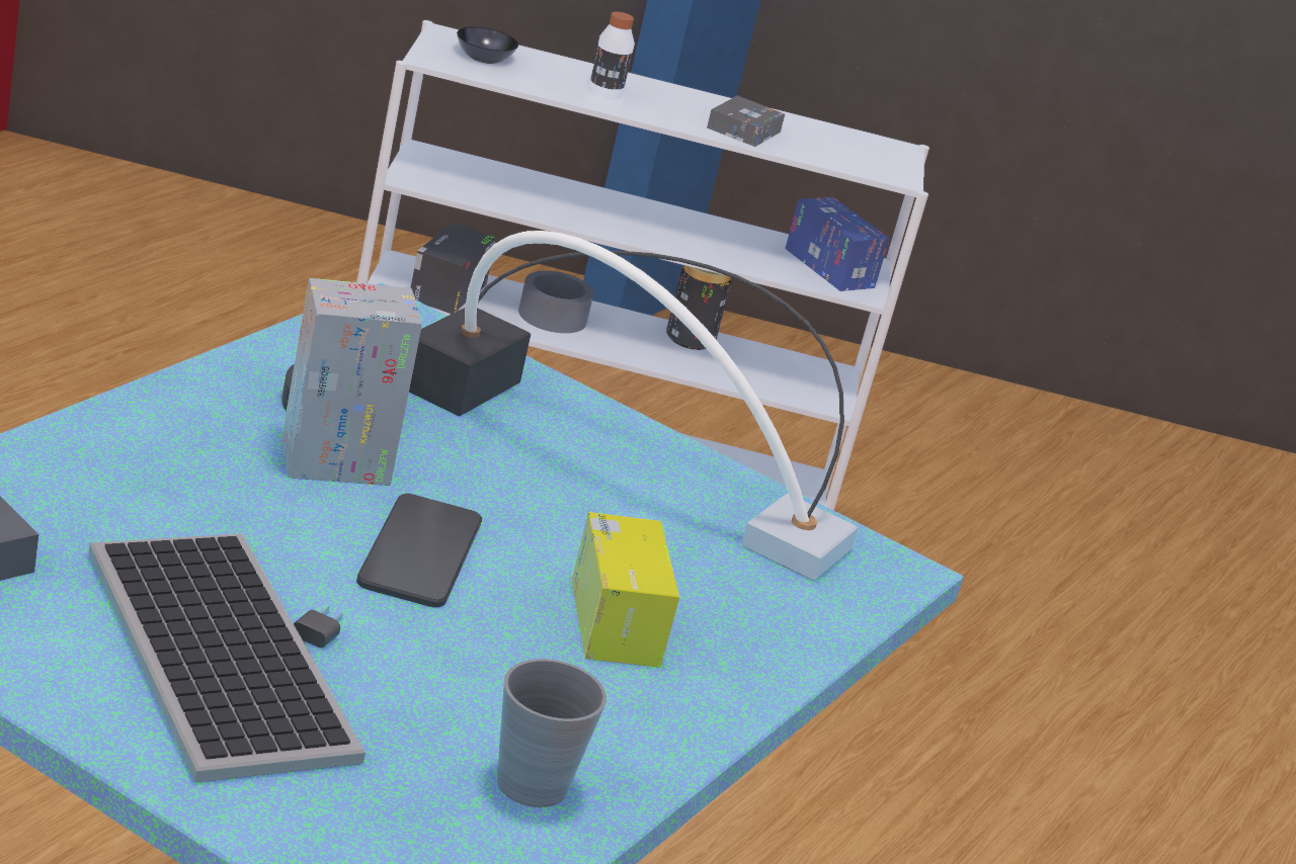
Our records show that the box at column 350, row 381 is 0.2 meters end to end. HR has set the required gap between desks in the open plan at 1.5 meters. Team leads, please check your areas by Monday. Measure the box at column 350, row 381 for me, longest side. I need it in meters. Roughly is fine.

0.2 meters.

